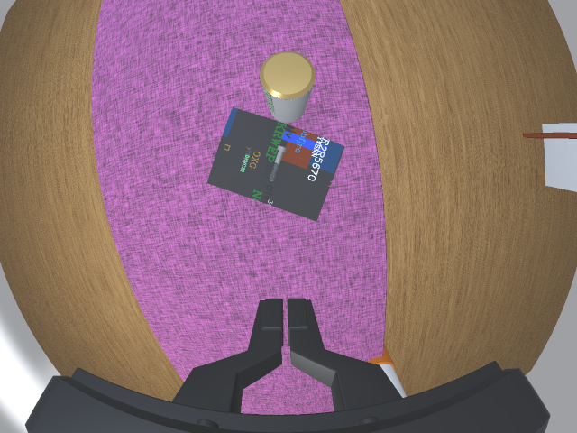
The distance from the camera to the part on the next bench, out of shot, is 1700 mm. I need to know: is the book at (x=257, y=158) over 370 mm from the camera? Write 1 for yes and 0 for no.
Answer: 0
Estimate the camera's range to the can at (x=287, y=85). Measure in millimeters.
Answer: ~187 mm.
